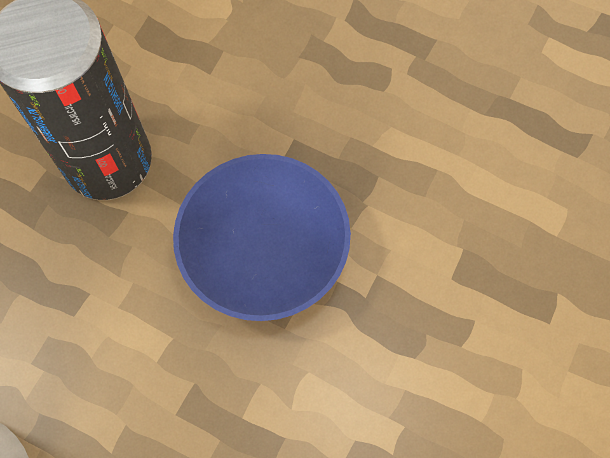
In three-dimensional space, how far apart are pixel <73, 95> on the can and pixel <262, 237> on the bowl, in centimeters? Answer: About 14.3 cm
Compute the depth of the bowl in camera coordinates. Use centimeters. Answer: About 48.5 cm
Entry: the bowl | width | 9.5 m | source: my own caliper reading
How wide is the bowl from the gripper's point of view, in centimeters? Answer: That 9.5 m doesn't fit this picture. I'd estimate 9.5 cm.
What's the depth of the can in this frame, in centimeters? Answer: About 38.7 cm
